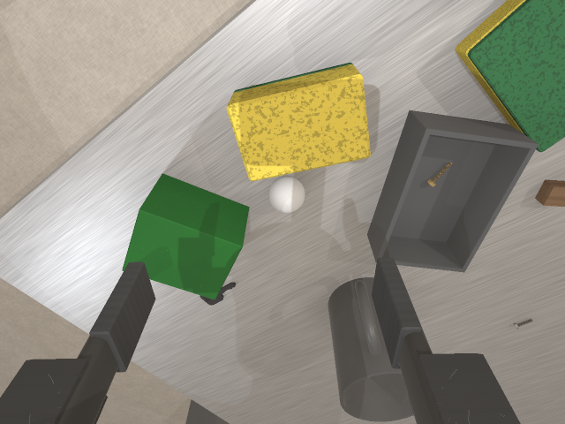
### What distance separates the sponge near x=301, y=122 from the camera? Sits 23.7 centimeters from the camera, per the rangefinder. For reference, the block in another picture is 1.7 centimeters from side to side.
23.7 centimeters

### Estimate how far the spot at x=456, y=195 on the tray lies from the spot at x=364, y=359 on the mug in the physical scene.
16.5 centimeters

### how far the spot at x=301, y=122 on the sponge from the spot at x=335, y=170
7.7 centimeters

